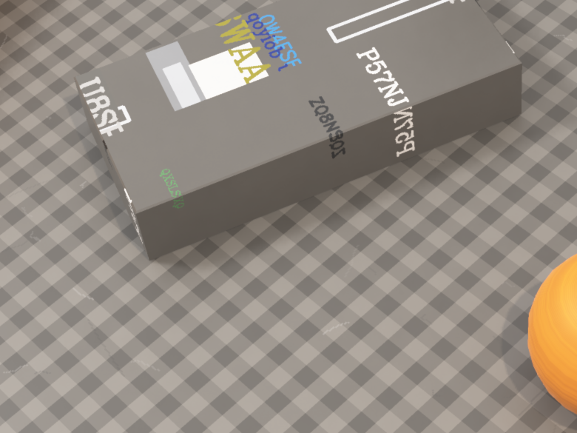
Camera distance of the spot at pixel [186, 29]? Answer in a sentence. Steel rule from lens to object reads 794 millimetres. The spot at pixel [186, 29] is at a depth of 794 millimetres.
